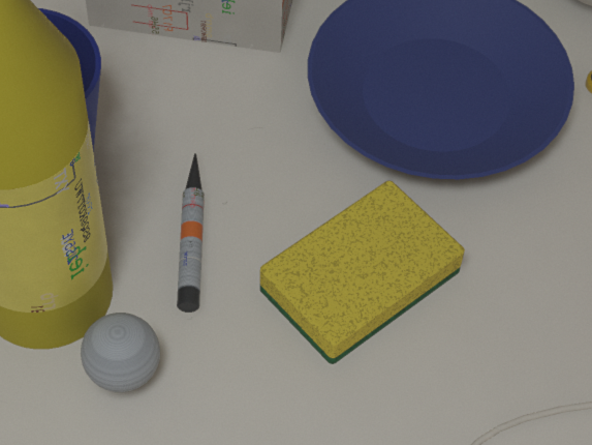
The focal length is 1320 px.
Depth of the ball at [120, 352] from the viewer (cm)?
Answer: The ball at [120, 352] is at a depth of 68.8 centimeters.
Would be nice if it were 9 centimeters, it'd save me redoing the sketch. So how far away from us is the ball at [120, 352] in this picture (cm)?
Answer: Measured from the camera, the ball at [120, 352] is 68.8 centimeters away.
